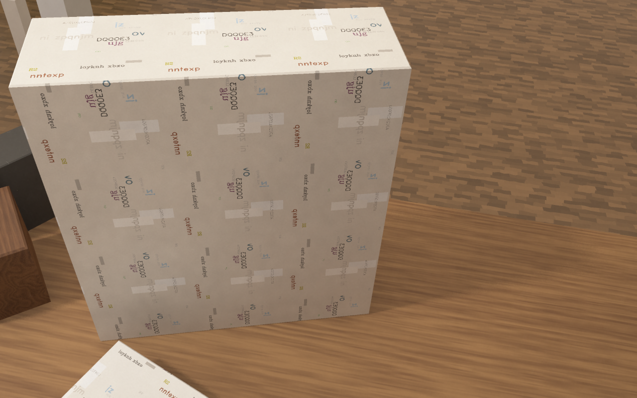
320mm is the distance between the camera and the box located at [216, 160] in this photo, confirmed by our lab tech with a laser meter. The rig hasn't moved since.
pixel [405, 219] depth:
508mm
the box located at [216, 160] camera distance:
320mm
